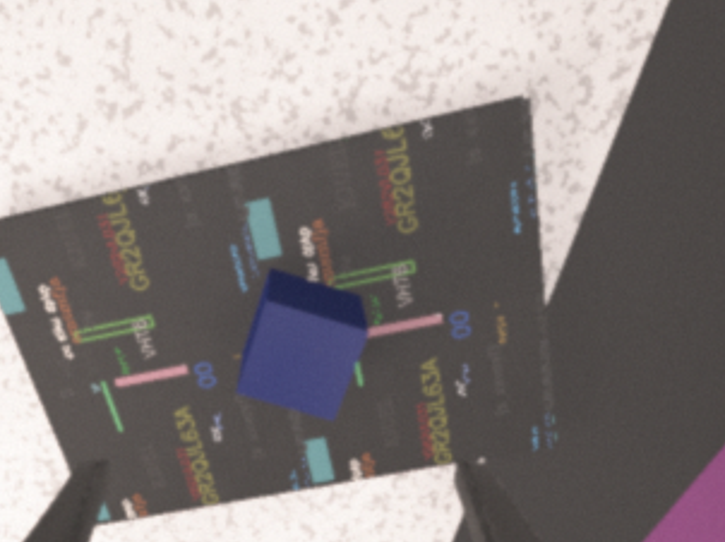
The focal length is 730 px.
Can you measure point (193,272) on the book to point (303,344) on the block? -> About 5 cm, straight-line.
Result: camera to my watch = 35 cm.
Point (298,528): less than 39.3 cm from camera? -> yes
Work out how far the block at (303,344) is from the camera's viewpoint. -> That's 21.7 cm.
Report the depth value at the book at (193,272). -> Looks like 24 cm.
